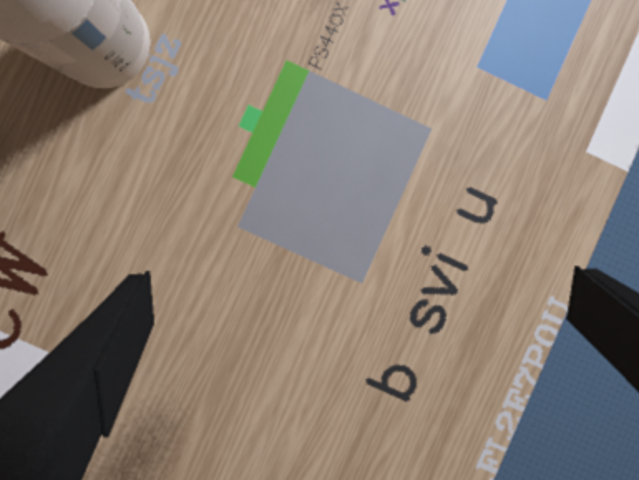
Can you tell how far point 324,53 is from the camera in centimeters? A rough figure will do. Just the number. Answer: 25
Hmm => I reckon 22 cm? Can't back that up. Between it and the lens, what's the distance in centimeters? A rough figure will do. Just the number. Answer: 25
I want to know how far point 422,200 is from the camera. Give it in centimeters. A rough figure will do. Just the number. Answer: 27
